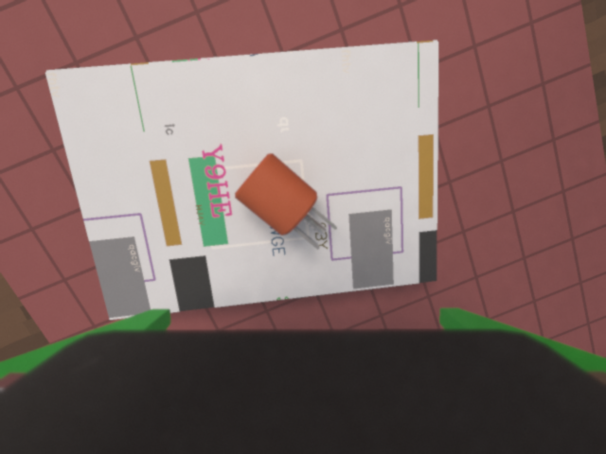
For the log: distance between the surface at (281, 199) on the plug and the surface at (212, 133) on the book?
5.6 cm

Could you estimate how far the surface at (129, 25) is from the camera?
17 cm

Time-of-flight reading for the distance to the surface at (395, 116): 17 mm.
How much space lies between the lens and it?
About 16.6 cm, going by the photo. Is 17 mm a typo?

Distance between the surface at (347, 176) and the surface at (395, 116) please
3.9 cm

